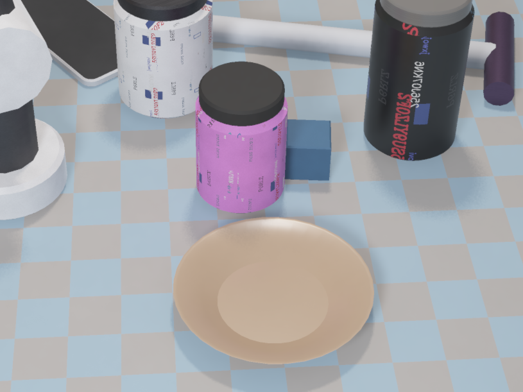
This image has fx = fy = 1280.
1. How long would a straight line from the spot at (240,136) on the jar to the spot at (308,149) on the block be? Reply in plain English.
As the crow flies, the spot at (240,136) on the jar to the spot at (308,149) on the block is 3.5 inches.
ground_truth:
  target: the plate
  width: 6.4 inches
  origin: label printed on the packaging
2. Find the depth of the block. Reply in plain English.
The distance from the camera to the block is 45.3 inches.
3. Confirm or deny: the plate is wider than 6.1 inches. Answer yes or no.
Yes.
